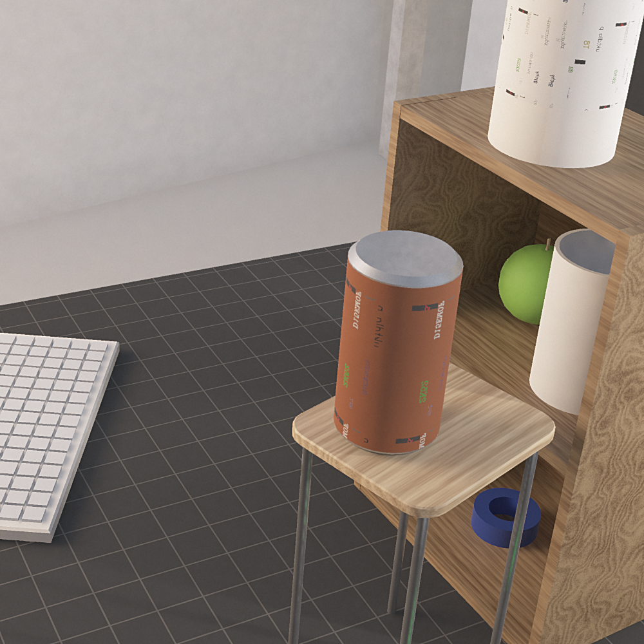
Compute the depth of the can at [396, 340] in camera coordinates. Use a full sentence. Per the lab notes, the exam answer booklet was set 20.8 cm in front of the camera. Relative to the camera, the can at [396, 340] sits at a depth of 64.7 cm.
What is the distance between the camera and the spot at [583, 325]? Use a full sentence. The depth of the spot at [583, 325] is 79.4 cm.
